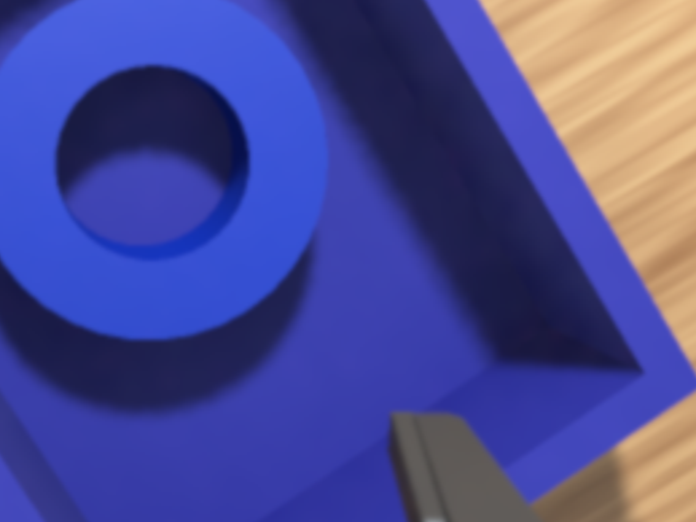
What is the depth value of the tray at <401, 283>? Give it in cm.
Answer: The depth is 25.4 cm.
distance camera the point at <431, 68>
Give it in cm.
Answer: The point at <431, 68> sits about 22.7 cm away.
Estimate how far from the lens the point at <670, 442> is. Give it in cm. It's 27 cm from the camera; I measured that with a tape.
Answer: The depth is 27 cm.
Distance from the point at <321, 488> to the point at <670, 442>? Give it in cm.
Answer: Straight line: 6.9 cm.
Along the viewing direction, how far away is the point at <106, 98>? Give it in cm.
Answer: It's 23.2 cm away.
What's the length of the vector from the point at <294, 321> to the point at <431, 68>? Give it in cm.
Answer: It comes to 5.3 cm.
